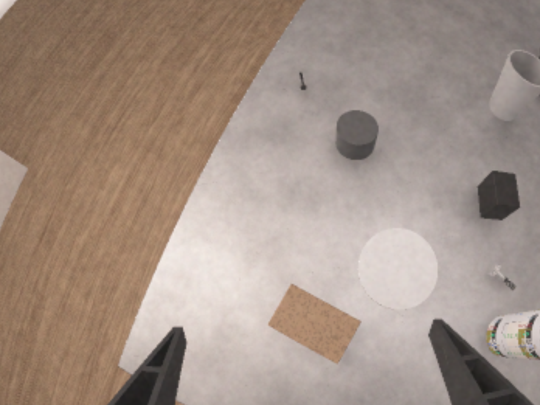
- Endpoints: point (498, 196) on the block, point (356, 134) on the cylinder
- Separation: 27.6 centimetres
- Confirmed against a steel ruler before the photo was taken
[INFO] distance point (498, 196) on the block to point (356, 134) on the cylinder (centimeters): 27.6
